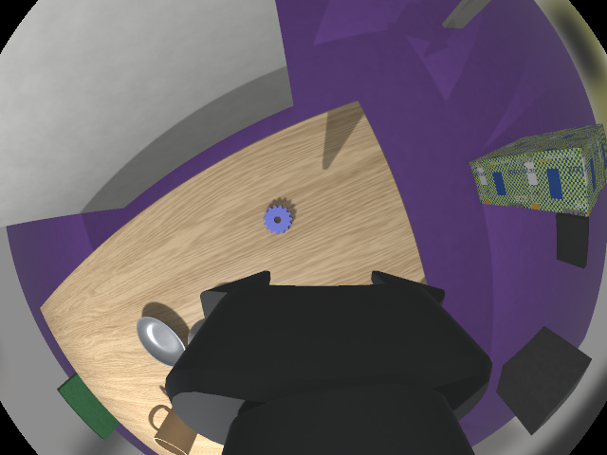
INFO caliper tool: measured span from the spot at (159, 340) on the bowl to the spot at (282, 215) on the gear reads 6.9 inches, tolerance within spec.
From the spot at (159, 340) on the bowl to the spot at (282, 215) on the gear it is 6.9 inches.
